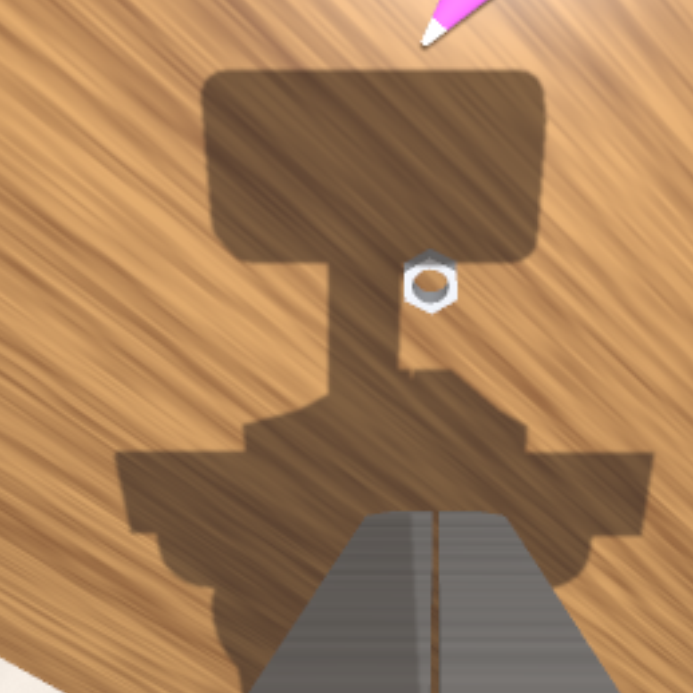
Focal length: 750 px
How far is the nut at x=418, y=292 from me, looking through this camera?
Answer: Approximately 185 millimetres.
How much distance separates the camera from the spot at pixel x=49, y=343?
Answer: The depth is 208 millimetres.
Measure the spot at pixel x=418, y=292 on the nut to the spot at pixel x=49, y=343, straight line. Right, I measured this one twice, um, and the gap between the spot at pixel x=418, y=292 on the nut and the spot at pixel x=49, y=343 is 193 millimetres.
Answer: Based on your figure, 193 millimetres.
